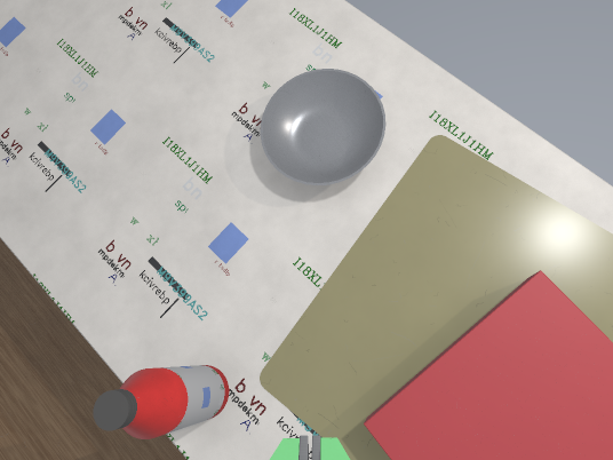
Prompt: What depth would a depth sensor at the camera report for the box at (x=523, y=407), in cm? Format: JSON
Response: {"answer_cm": 46.1}

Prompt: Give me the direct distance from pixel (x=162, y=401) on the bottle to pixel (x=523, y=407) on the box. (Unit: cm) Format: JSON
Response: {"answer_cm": 33}

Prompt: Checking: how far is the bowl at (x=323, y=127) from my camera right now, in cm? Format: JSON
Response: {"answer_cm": 62.4}

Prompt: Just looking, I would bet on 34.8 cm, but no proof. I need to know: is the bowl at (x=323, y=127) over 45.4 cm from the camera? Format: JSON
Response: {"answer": true}

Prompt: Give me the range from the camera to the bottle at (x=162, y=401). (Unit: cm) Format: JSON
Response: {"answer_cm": 43.2}

